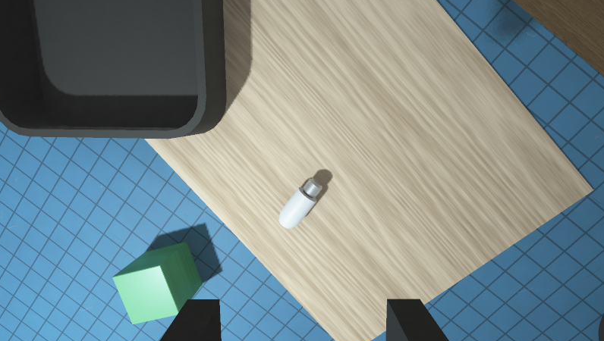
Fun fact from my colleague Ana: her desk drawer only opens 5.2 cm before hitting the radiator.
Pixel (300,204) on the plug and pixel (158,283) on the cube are 13.7 cm apart.
